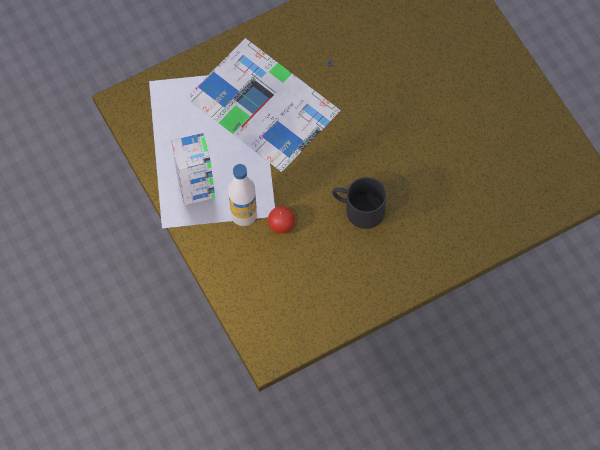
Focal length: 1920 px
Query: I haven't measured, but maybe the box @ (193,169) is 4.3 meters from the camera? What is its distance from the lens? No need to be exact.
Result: About 4.2 meters
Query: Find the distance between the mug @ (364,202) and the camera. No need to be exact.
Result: About 4.4 meters
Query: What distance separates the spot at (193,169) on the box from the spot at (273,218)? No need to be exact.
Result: About 0.2 meters
